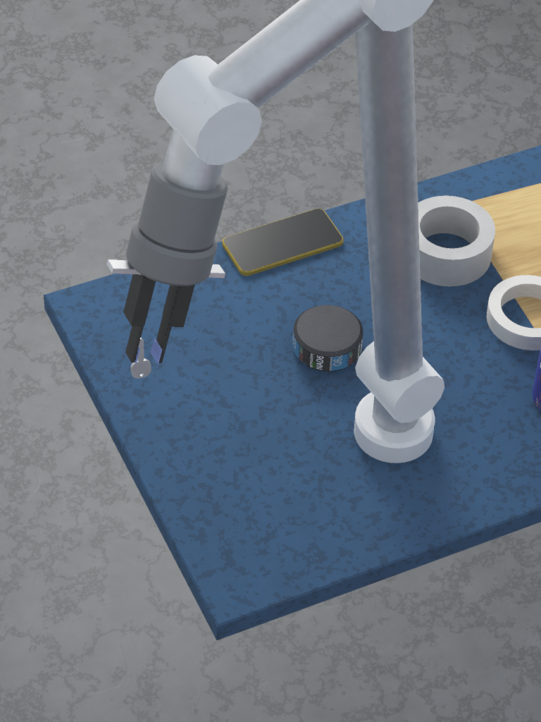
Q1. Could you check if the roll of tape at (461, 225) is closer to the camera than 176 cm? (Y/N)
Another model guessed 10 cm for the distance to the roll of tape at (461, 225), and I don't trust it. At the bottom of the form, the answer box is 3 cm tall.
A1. N.

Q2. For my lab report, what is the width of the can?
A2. 8 cm.

